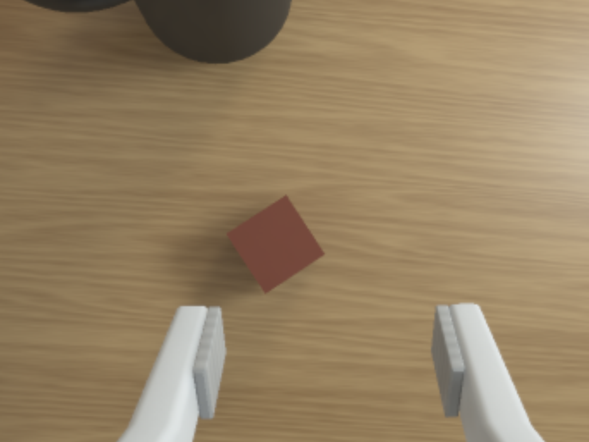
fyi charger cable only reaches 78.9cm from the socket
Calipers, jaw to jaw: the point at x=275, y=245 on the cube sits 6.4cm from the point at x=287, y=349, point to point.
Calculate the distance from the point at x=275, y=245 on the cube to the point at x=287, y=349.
6.4cm
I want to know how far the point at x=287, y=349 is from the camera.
32cm
